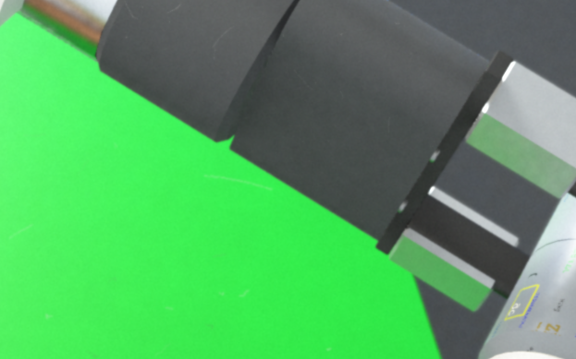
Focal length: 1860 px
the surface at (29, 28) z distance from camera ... 107.7 centimeters
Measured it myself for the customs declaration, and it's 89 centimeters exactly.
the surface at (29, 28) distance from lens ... 89 centimeters
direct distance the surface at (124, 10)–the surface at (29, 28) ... 39.2 centimeters
